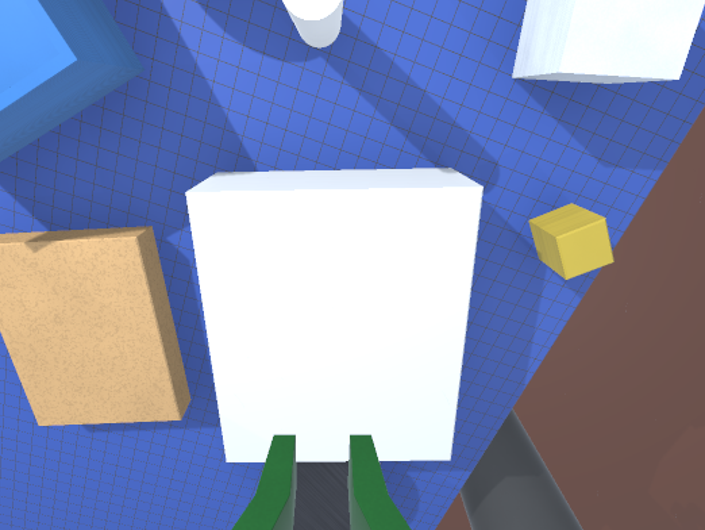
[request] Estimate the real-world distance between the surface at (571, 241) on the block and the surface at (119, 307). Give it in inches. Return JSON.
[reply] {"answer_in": 9.8}
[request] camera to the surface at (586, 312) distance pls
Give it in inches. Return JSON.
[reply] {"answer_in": 46.3}
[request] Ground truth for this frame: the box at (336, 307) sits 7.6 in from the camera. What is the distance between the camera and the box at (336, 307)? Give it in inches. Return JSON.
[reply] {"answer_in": 7.6}
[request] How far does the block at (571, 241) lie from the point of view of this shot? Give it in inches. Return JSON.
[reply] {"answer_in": 8.2}
